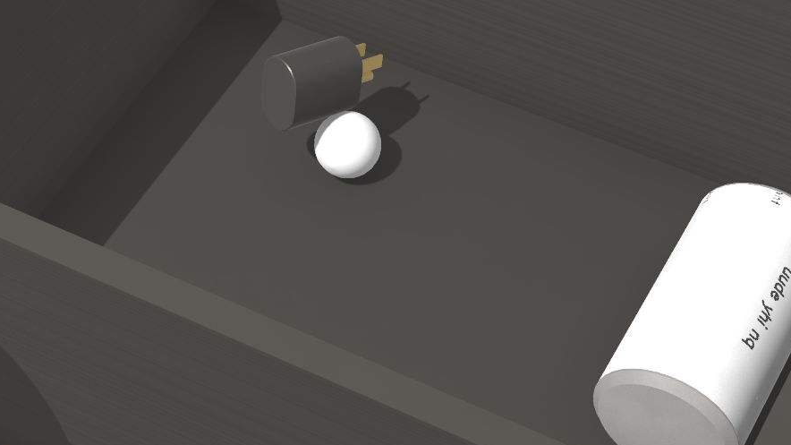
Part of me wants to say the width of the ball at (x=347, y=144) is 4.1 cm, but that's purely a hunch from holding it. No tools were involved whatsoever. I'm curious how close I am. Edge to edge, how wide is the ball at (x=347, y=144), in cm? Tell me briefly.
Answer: Just about 3.1 cm.
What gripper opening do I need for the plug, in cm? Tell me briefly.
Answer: Somewhere near 3.4 cm.
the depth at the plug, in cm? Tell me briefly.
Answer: 88.9 cm from the camera.
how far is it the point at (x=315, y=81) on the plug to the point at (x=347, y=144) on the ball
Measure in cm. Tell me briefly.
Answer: My estimate is 3.6 cm.
